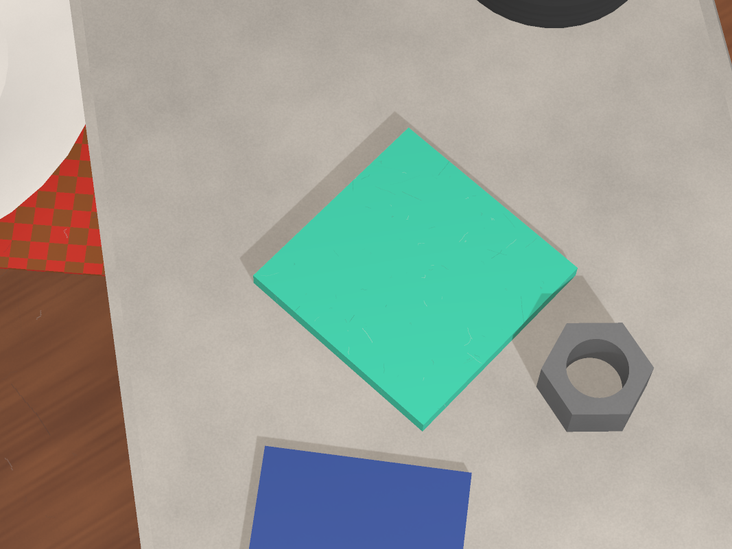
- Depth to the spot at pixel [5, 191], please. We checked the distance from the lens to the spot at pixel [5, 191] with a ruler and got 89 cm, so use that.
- 89 cm
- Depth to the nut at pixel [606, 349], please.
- Roughly 61.9 cm
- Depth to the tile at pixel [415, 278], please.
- Roughly 63.1 cm
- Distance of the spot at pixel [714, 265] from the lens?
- Roughly 64.1 cm
